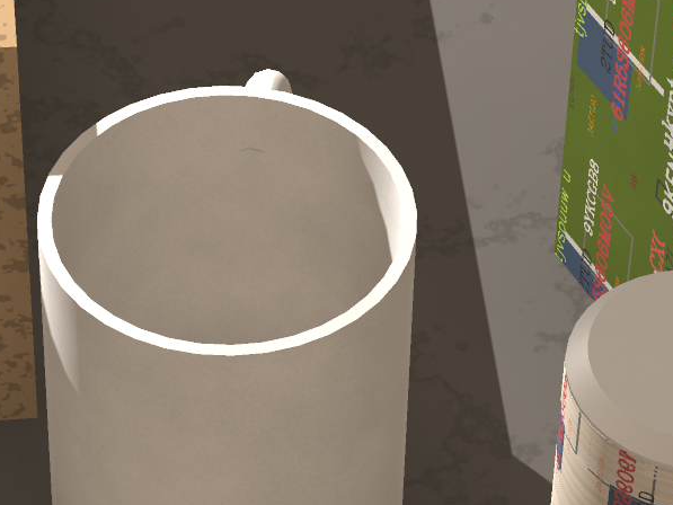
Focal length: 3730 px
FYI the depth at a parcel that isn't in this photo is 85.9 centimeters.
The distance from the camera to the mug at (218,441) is 78.3 centimeters.
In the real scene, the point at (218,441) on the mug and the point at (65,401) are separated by 4 centimeters, point to point.
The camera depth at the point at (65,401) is 80.3 centimeters.
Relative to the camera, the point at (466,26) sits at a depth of 98.7 centimeters.
